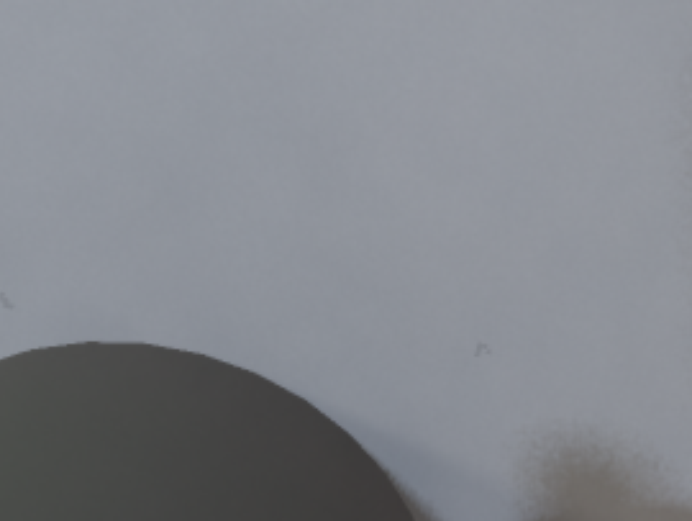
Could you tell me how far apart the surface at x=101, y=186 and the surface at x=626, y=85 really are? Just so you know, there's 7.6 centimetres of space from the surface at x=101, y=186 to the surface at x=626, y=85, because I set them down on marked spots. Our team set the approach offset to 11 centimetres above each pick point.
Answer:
That's given as 7.6 centimetres.
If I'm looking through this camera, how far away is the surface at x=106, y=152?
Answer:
21.6 centimetres.
